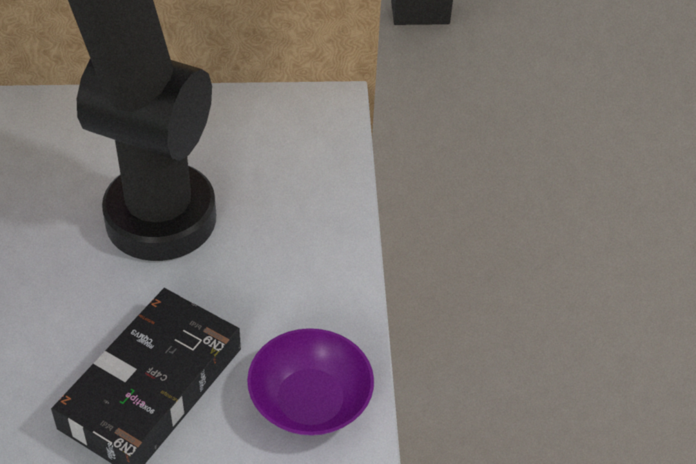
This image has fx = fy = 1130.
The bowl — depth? 1017 mm
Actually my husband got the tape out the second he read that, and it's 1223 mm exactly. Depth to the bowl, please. 1223 mm
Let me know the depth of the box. 1183 mm
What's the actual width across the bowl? 133 mm
